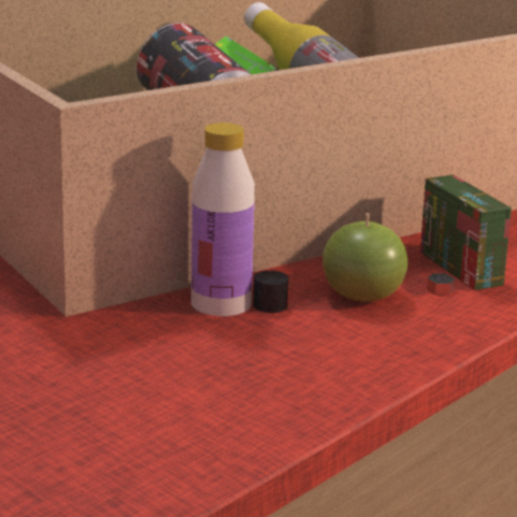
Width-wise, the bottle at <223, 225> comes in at 5 cm.
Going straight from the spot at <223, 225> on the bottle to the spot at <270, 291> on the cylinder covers 7 cm.
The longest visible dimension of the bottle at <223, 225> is 15 cm.
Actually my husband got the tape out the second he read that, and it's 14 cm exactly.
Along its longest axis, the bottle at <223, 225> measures 14 cm.
